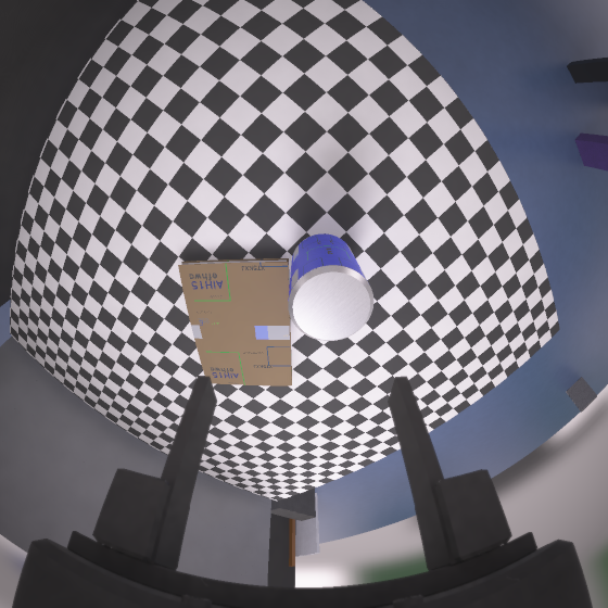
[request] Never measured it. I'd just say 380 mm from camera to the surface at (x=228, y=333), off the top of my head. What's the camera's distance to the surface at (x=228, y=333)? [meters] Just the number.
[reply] 0.359
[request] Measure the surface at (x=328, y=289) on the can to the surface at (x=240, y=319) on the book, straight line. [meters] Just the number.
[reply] 0.167
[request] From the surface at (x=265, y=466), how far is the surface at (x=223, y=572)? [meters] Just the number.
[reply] 0.344
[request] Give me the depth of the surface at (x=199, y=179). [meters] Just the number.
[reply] 0.272
